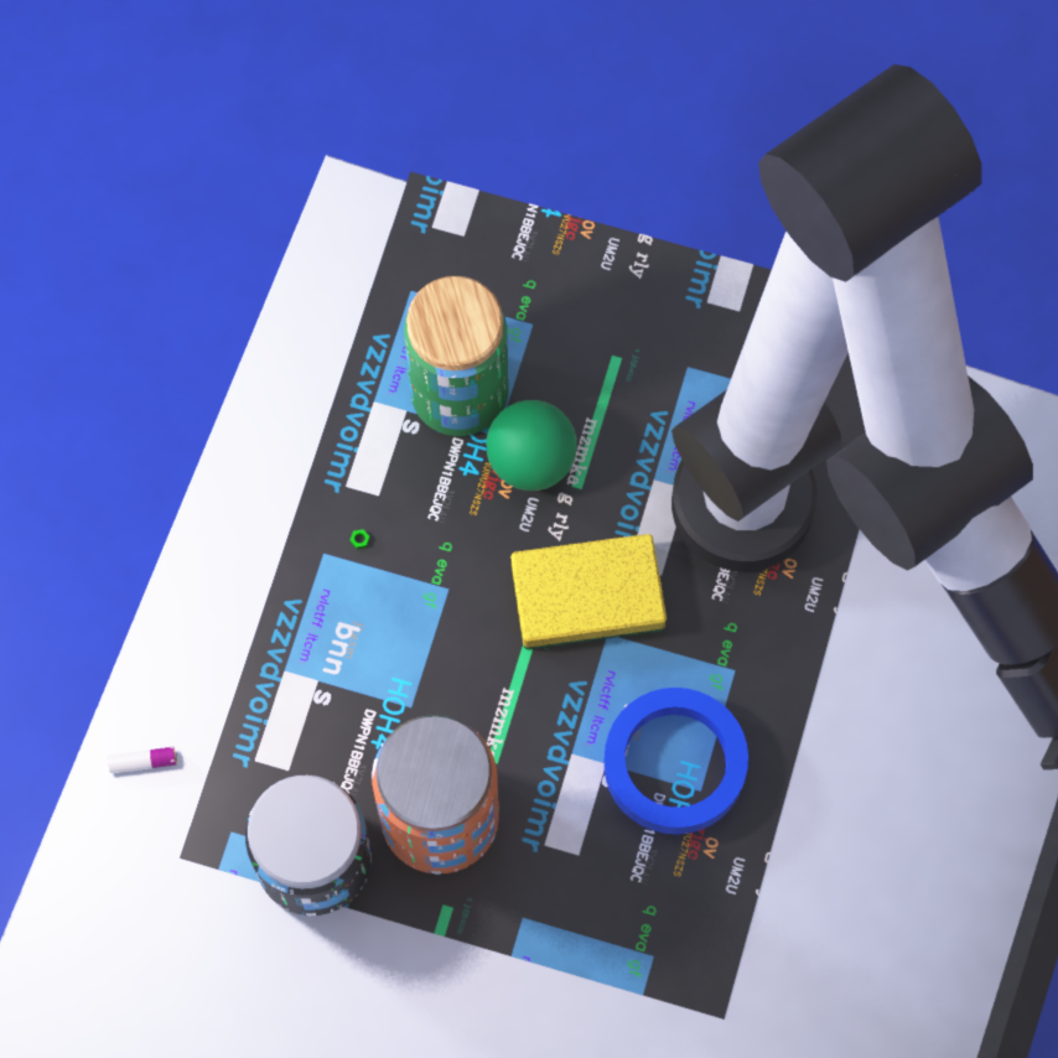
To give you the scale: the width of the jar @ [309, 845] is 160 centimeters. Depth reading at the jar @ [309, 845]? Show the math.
160 centimeters can't be right, so I'll go by the picture.
Actual size ≈ 8.5 cm
Opposite edges: (251, 864), (366, 826)
Size in pixels = √((366 - 251)² + (864 - 826)²) = 121 px
Focal length ≈ 2990 px
Depth = focal length · actual size / size in pixels = 2990 · 8.5 / 121 = 210.0 cm
